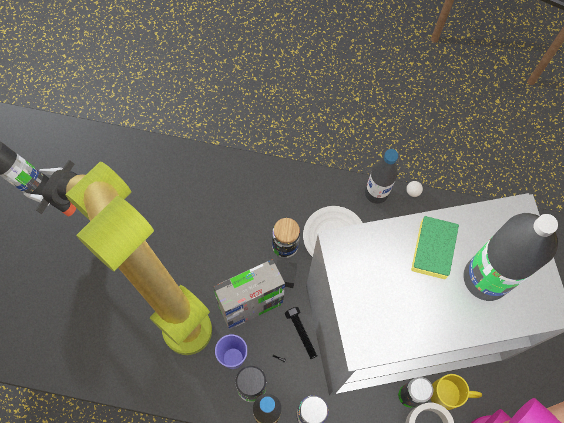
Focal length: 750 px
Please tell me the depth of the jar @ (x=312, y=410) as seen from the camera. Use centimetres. Around 156.6cm
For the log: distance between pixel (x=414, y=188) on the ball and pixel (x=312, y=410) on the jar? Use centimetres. Around 60.5cm
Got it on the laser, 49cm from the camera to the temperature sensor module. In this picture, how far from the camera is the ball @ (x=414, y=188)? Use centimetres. Around 184.1cm
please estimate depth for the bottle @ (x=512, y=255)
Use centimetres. Around 114.4cm
